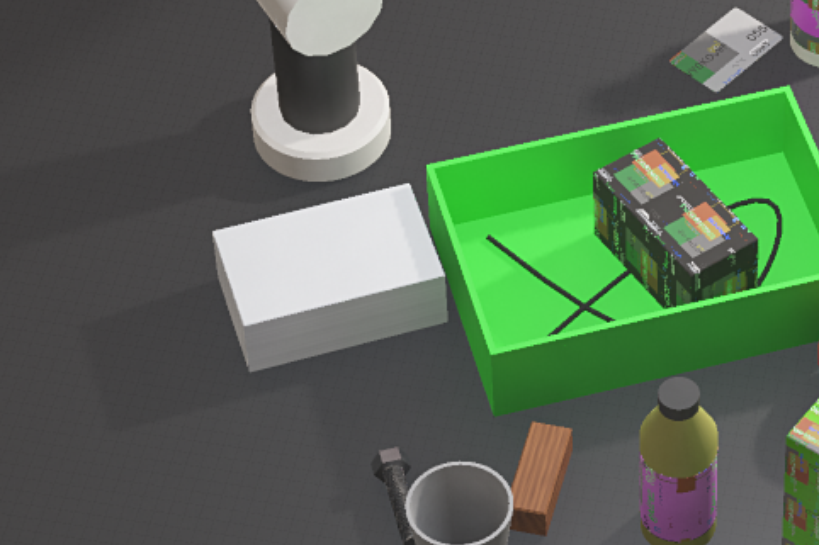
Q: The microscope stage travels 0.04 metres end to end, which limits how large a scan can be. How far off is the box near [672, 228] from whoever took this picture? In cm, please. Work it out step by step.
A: Physical size ≈ 14.1 cm
Edge pixels: (609, 164), (729, 294)
Size in pixels = √((729 - 609)² + (294 - 164)²) = 177 px
Focal length ≈ 3690 px
Depth = focal length × physical size / size in pixels = 3690 × 14.1 / 177 = 293.9 cm
